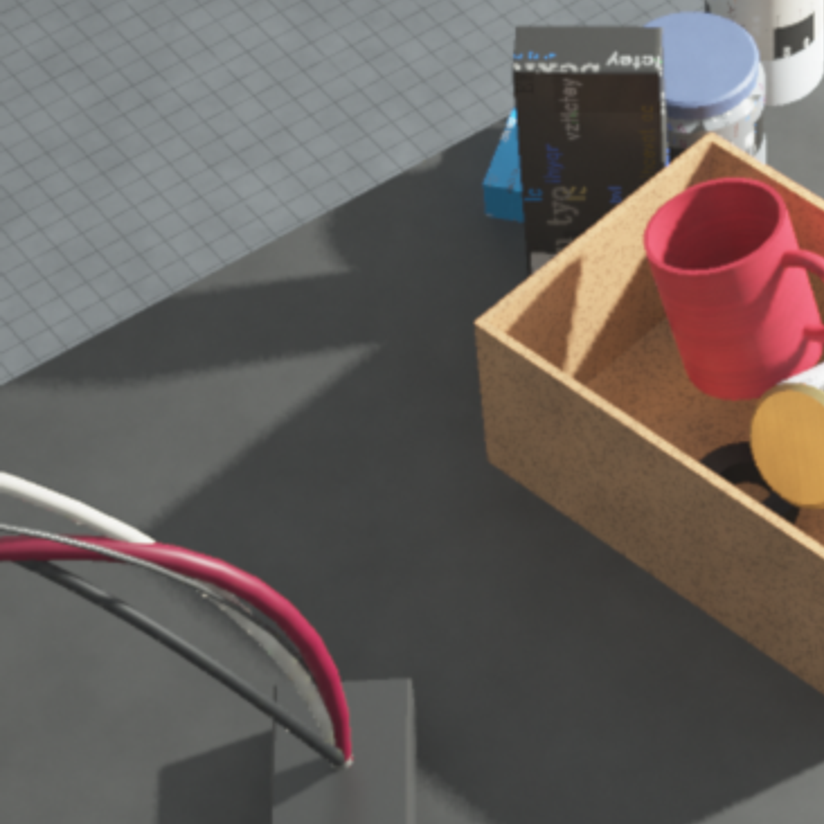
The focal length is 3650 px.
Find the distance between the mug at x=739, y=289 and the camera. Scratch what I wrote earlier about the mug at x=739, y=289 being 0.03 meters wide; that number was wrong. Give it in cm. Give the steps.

Actual span ≈ 8.8 cm
Edge pixels: (669, 323), (798, 250)
Span in pixels = √((798 - 669)² + (323 - 250)²) = 148 px
Distance = focal length · actual span / span in pixels = 3650 · 8.8 / 148 = 217.0 cm
